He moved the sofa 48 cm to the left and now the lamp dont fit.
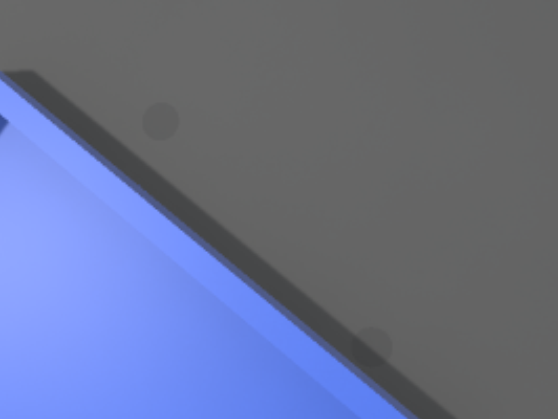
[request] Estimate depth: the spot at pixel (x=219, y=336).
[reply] Roughly 15 cm.
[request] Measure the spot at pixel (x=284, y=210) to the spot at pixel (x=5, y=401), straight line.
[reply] Roughly 6.8 cm.
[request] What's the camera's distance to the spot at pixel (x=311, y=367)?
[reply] Roughly 13.6 cm.
